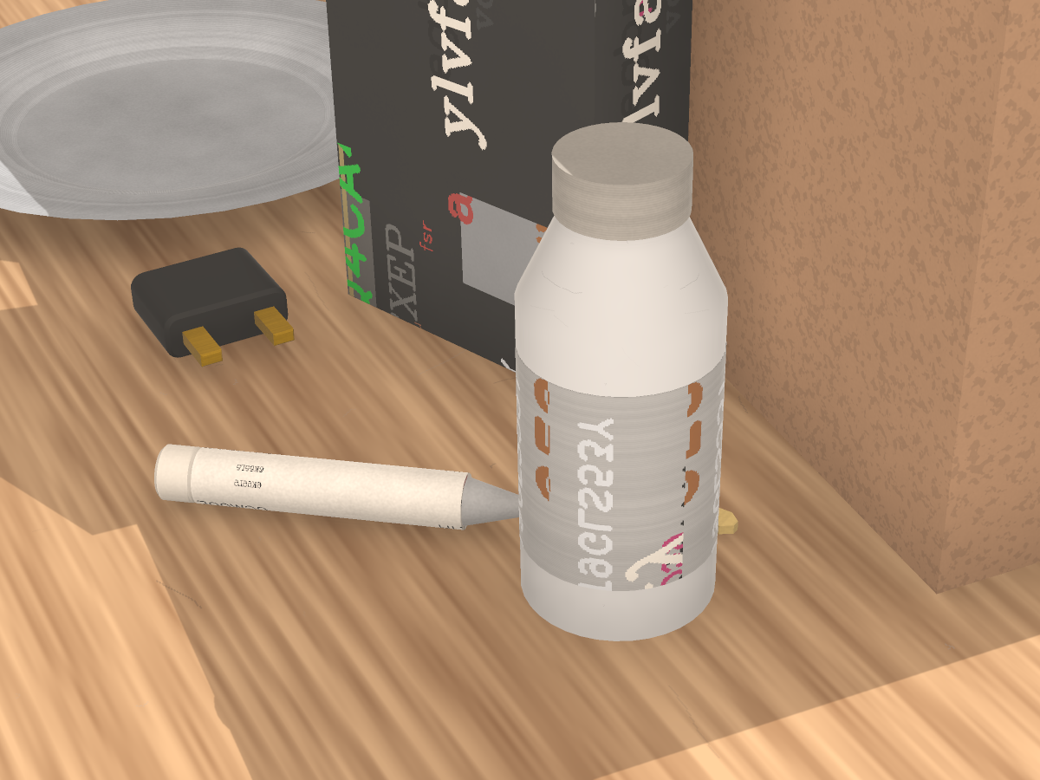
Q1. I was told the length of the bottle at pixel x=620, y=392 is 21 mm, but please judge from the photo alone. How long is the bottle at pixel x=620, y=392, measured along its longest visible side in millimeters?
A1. 121 mm

